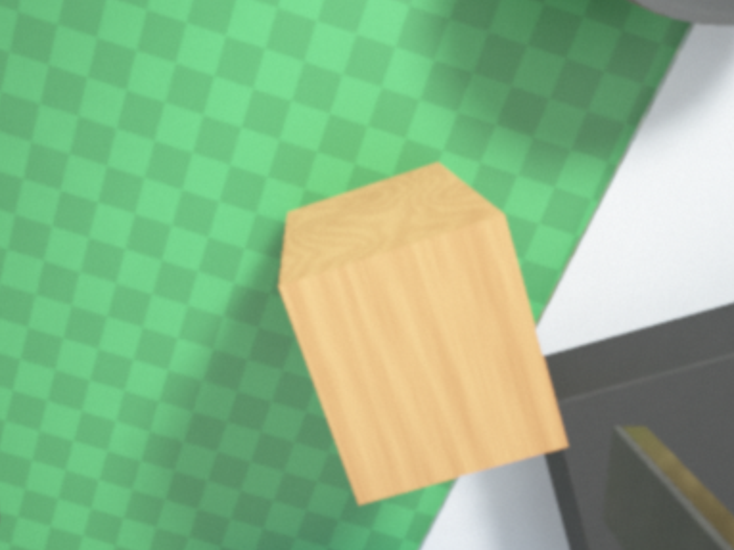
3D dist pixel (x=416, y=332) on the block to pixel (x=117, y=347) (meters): 0.134
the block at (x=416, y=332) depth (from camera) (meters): 0.171
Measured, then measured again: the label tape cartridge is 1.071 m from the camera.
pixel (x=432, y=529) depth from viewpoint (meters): 0.283
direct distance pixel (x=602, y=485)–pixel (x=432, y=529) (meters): 0.073
